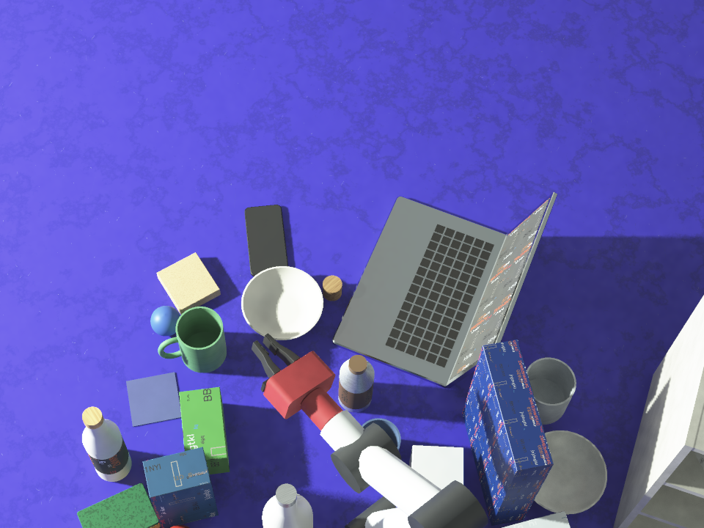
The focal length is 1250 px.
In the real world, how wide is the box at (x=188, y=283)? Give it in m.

0.08 meters

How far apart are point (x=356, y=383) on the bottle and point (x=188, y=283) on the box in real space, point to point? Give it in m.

0.38 meters

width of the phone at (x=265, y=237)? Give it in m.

0.07 meters

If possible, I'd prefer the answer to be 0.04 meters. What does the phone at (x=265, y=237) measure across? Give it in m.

0.07 meters

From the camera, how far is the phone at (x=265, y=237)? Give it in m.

2.29 meters

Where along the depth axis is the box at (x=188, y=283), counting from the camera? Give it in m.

2.22 meters

